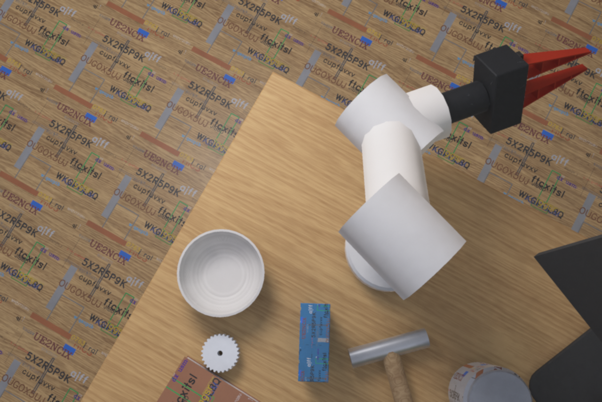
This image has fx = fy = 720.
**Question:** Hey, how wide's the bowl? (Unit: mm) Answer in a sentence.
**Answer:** The bowl measures 120mm across.

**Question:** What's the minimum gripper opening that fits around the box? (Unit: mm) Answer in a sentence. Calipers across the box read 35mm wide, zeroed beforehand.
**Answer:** Edge to edge, the box spans 35mm.

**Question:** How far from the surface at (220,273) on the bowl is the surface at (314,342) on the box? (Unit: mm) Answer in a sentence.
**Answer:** In the real scene, the surface at (314,342) on the box and the surface at (220,273) on the bowl are separated by 228mm, point to point.

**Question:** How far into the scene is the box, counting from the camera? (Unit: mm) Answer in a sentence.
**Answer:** Seen from the camera, the box lies at a depth of 837mm.

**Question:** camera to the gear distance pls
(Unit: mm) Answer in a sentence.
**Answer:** The gear is at a depth of 981mm.

